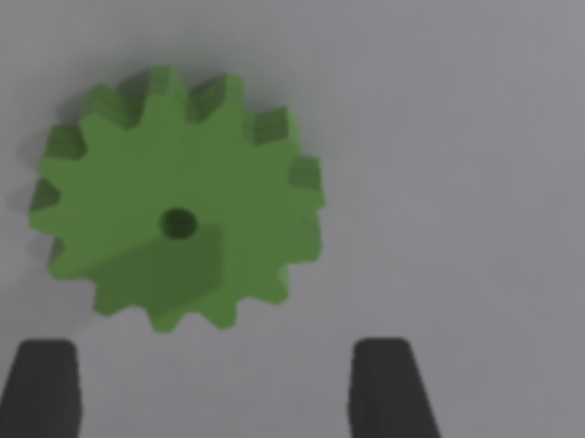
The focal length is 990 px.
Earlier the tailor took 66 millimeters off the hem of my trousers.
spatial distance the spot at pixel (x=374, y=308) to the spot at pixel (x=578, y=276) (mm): 39
